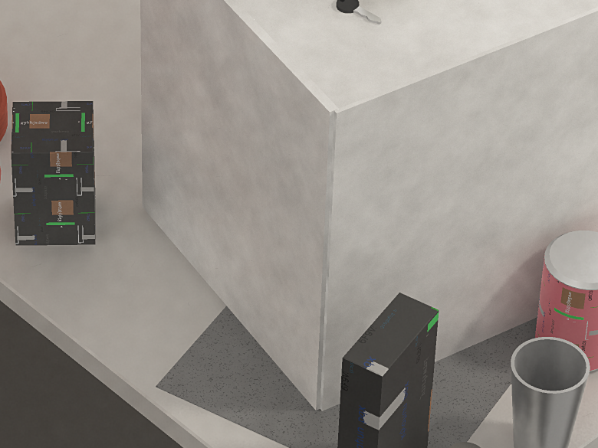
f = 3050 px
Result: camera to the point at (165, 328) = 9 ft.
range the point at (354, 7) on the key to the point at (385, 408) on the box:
1 ft
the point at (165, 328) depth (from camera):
9 ft
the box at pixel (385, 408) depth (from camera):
8 ft
